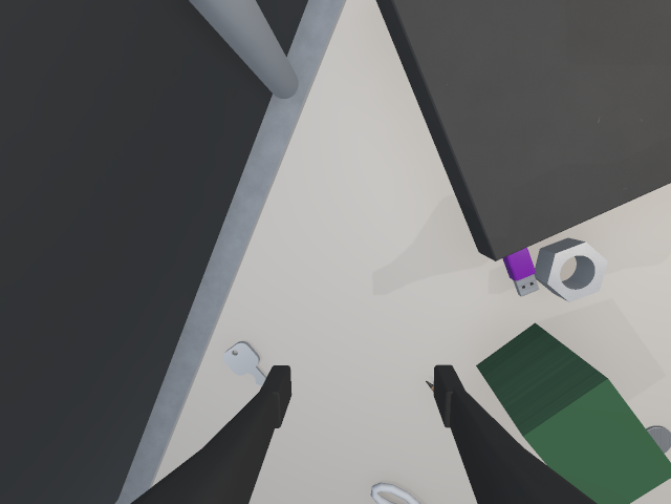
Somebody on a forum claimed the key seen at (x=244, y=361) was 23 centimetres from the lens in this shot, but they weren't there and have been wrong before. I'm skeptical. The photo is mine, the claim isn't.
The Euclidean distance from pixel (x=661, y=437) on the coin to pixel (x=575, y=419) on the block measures 14.2 centimetres.
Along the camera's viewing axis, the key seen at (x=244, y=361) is 22.5 centimetres out.
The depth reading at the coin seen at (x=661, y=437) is 21.7 centimetres.
